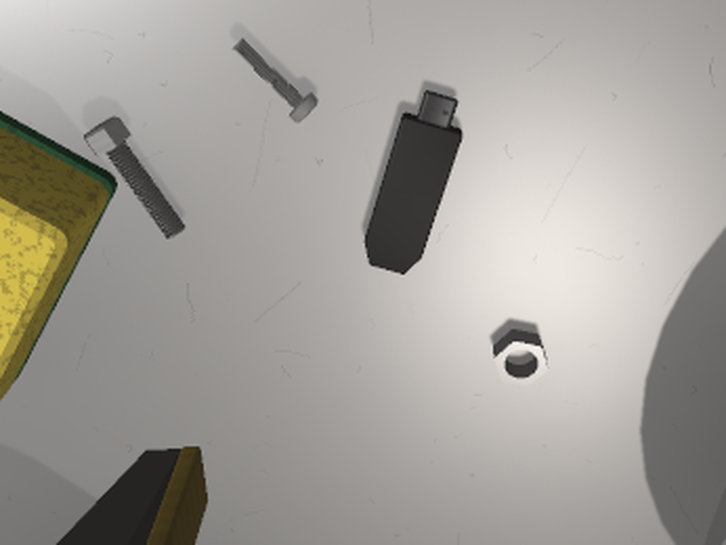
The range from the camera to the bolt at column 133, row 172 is 22.8 cm.
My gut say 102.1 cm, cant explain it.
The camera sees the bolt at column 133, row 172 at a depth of 22.8 cm.
